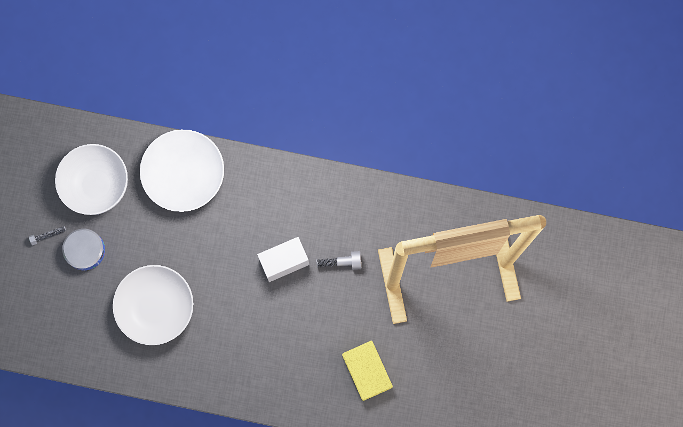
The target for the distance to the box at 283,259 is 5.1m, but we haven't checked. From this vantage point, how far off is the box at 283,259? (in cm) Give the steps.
Physical size ≈ 9.1 cm
Edge pixels: (263, 268), (303, 250)
Size in pixels = √((303 − 263)² + (268 − 250)²) = 44 px
Focal length ≈ 1260 px
Distance = focal length × physical size ÷ size in pixels = 1260 × 9.1 ÷ 44 = 260.6 cm
